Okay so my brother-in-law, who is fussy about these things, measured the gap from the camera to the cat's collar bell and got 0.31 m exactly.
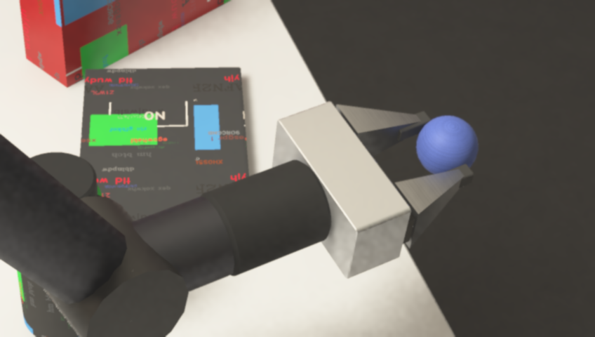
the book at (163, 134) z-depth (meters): 1.1
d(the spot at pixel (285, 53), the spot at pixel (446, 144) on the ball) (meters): 0.4
